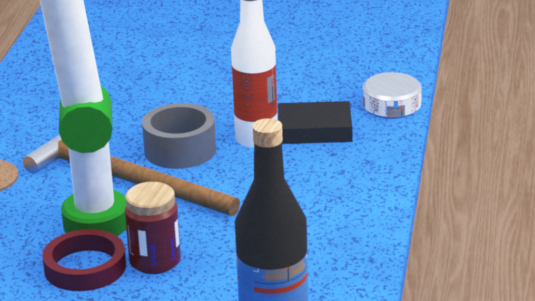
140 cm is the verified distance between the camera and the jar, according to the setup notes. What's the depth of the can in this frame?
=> 167 cm
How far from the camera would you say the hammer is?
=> 155 cm
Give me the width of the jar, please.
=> 5 cm
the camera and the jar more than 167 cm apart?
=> nope
